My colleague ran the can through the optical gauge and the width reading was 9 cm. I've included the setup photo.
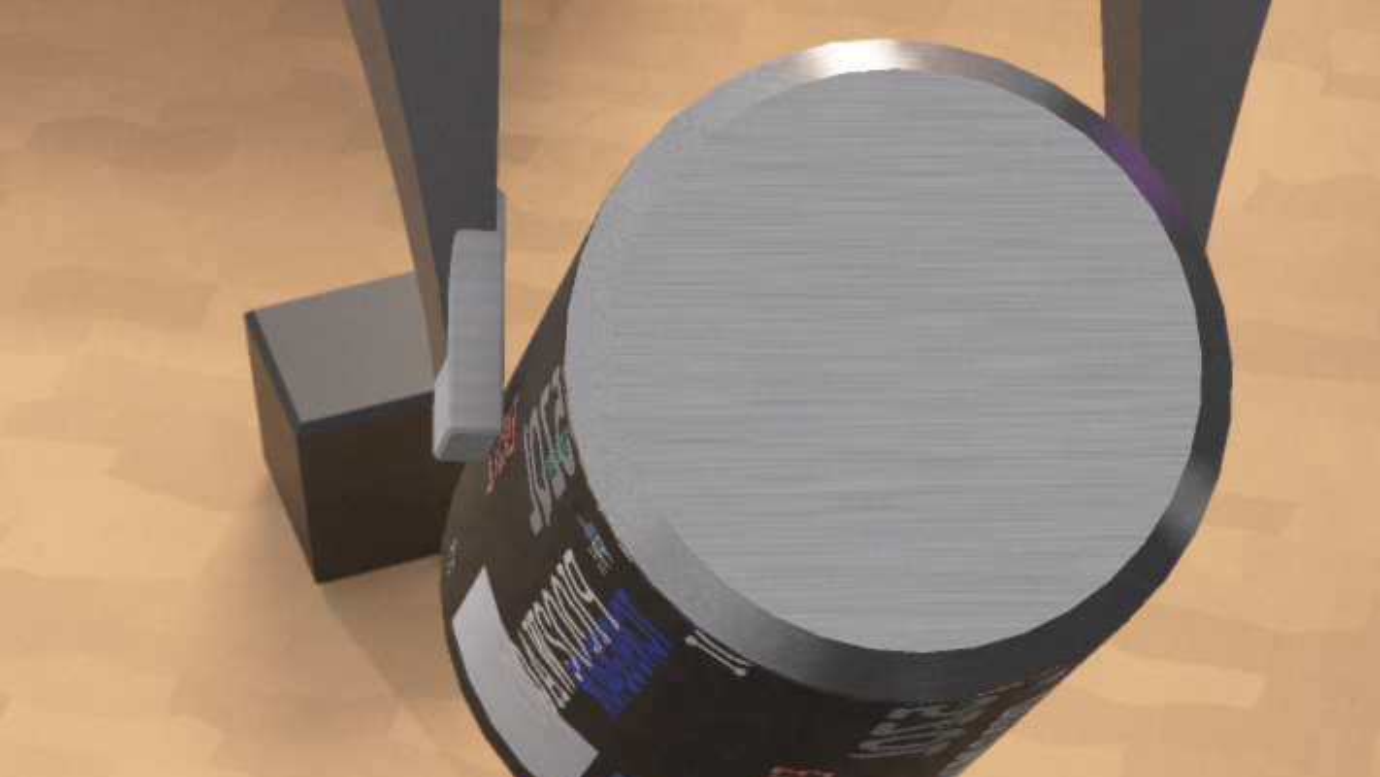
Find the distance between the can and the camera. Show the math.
True size = 9.0 cm (as stated)
Endpoints: (591, 228), (1050, 688)
Apparent size = √((1050 - 591)² + (688 - 228)²) = 650 px
Focal length ≈ 6810 px
Depth = focal length · true size / apparent size = 6810 · 9.0 / 650 = 94.3 cm
